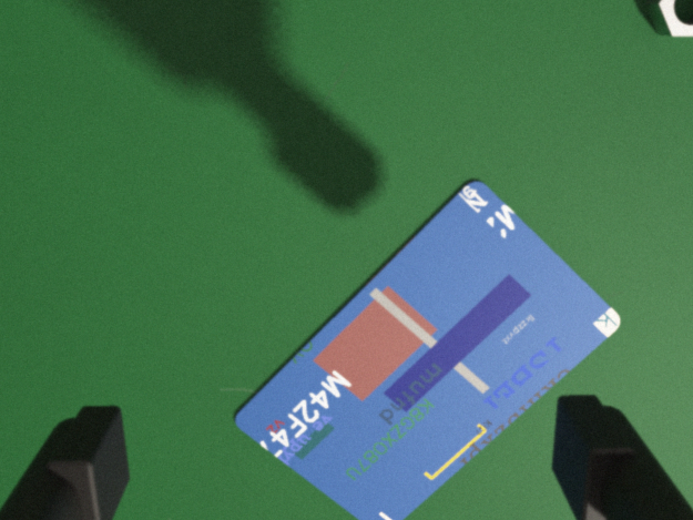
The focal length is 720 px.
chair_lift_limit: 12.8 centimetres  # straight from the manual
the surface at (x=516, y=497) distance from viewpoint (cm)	19.5
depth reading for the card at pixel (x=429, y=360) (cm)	18
